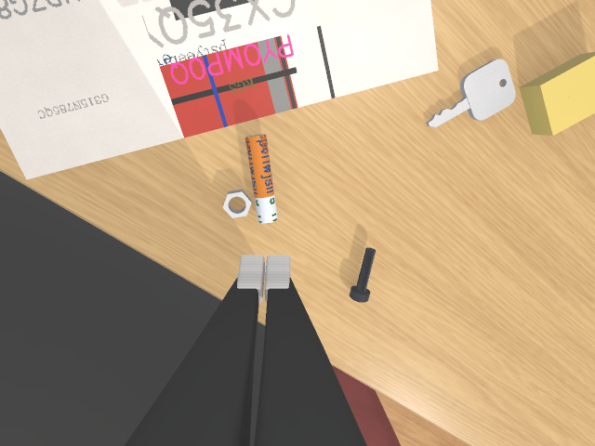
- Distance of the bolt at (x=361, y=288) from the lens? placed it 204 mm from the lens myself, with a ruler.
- 204 mm
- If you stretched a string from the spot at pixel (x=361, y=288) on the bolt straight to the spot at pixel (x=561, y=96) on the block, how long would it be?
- around 142 mm
